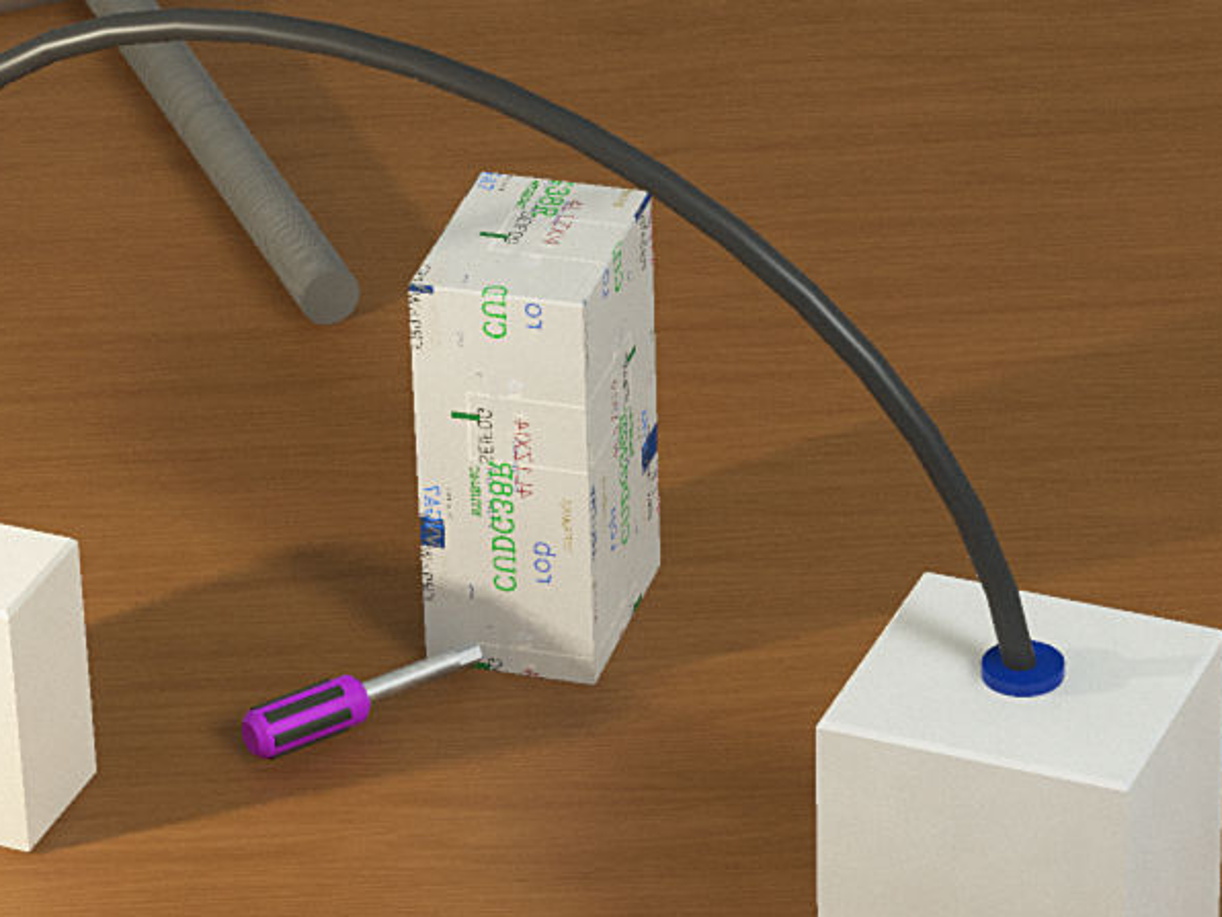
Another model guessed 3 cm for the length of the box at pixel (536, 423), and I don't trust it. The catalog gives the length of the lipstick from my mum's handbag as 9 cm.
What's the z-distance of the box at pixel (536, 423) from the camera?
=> 248 cm
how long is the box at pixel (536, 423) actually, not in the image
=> 18 cm
